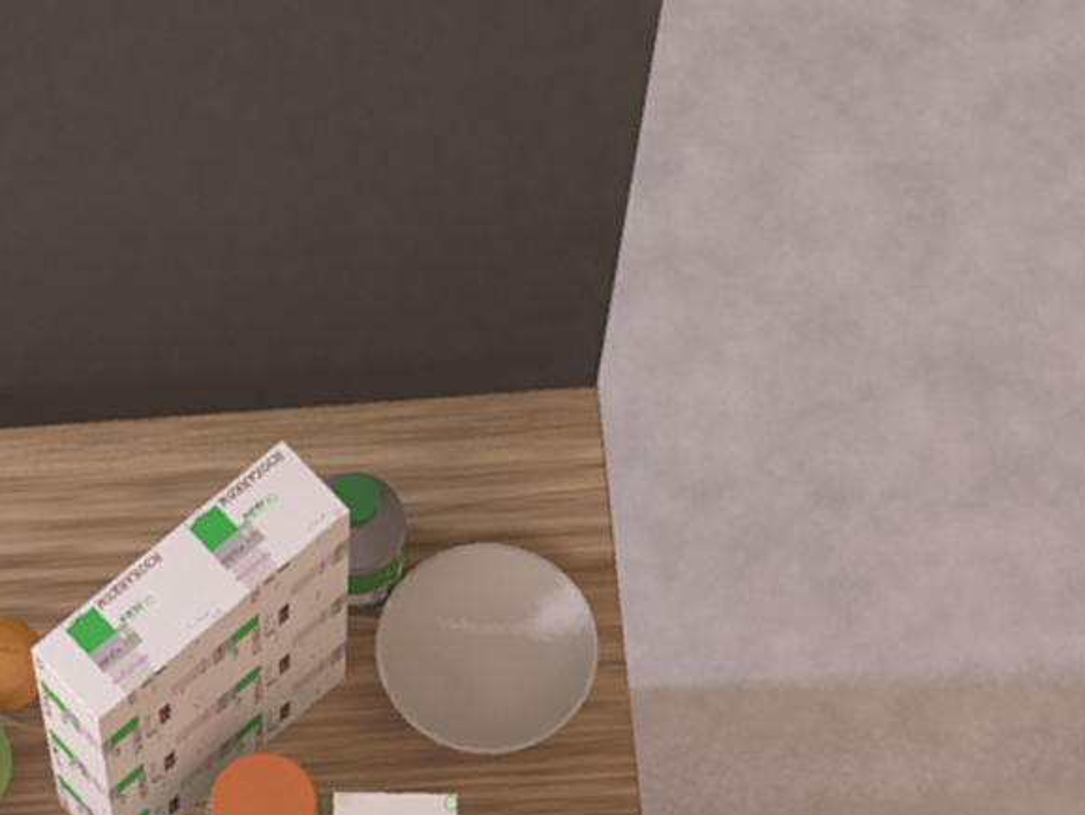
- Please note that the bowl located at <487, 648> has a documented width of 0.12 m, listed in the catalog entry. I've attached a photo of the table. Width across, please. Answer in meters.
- 0.12 meters.
